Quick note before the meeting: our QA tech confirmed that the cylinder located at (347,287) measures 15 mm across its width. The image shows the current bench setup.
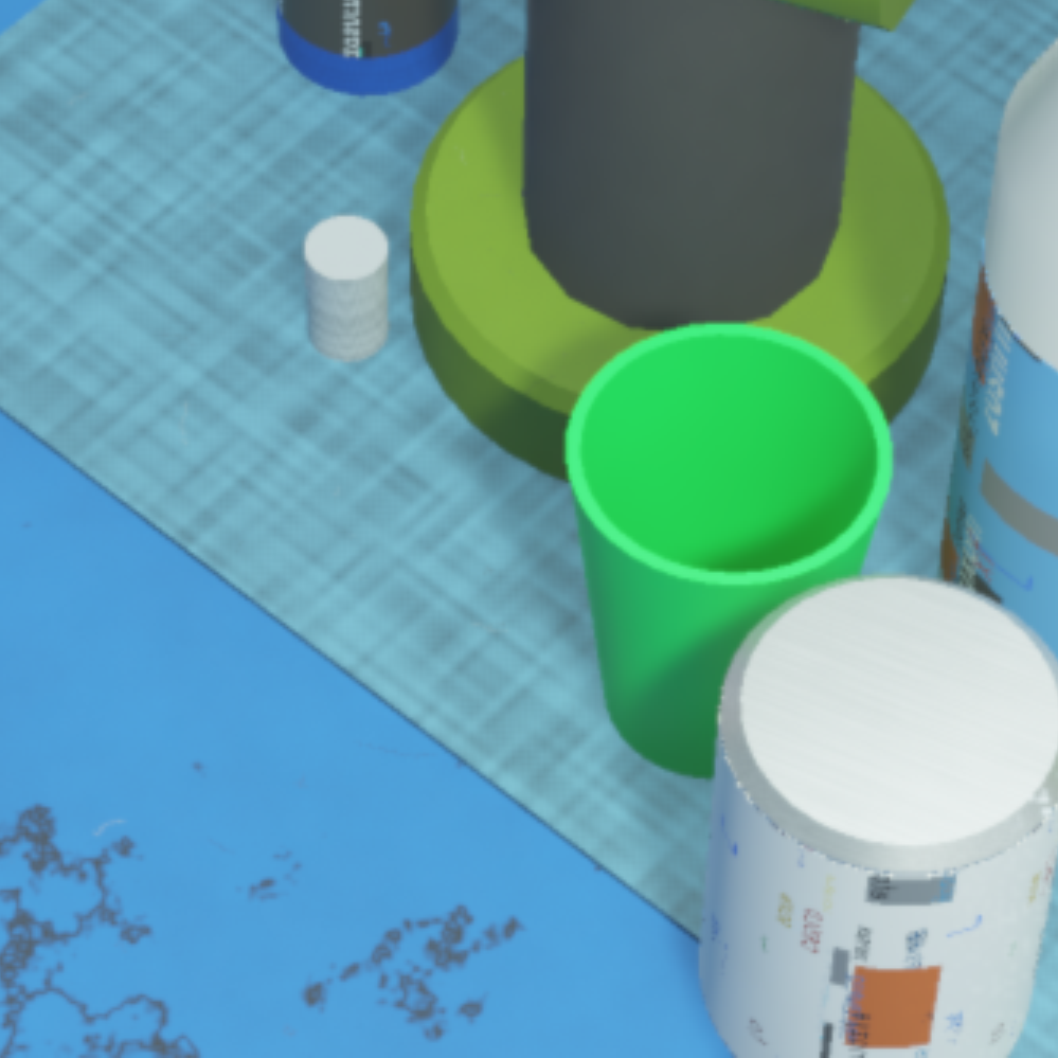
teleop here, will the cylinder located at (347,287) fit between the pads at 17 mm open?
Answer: yep
